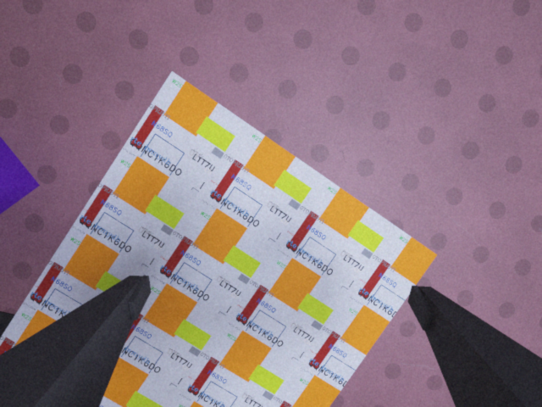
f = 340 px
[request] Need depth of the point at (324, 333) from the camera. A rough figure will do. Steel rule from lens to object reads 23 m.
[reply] Roughly 23cm. The 23 m figure must have the wrong number or unit.
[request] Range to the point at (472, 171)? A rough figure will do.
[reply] approx. 23cm
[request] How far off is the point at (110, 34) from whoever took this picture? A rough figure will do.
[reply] approx. 21cm
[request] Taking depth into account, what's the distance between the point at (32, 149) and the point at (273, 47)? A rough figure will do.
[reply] approx. 16cm
